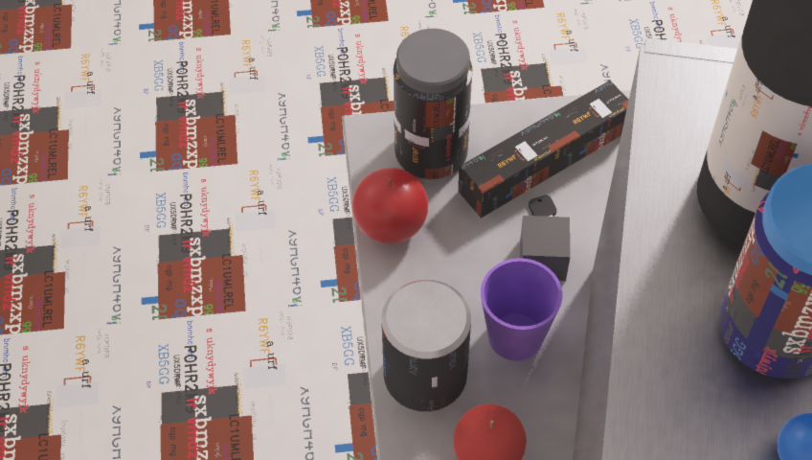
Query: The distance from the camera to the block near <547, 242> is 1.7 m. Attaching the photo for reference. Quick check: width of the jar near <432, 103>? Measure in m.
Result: about 0.09 m
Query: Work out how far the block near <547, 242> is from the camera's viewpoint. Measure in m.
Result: 1.7 m
